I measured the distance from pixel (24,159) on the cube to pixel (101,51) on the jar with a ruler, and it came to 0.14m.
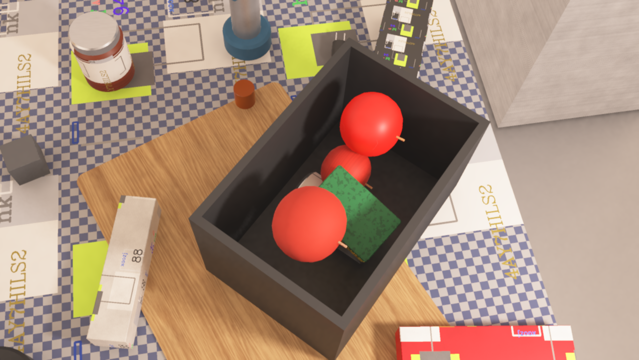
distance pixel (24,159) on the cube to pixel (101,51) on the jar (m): 0.14
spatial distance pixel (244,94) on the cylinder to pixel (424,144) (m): 0.211
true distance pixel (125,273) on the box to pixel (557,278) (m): 1.008
